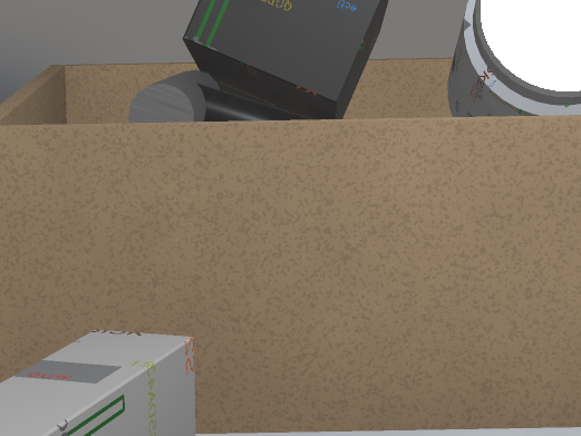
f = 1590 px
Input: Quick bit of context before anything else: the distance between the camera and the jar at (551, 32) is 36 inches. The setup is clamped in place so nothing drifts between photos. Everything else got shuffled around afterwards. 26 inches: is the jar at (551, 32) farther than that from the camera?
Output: Yes.
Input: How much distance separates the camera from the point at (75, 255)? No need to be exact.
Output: 31 inches.
